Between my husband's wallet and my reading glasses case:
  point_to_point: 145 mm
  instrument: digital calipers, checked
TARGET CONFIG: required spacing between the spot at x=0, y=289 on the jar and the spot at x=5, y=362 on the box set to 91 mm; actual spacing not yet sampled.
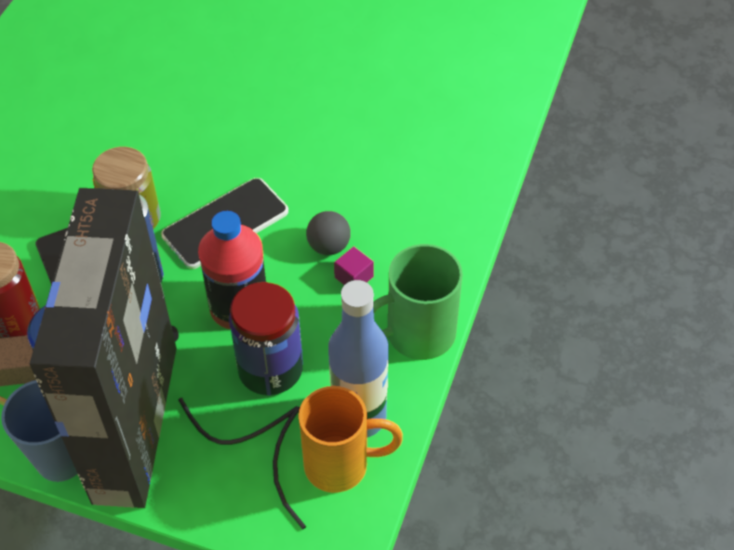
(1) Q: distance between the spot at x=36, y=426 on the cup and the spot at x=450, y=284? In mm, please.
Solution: 473 mm
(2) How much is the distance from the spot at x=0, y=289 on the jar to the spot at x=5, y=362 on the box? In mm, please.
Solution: 88 mm
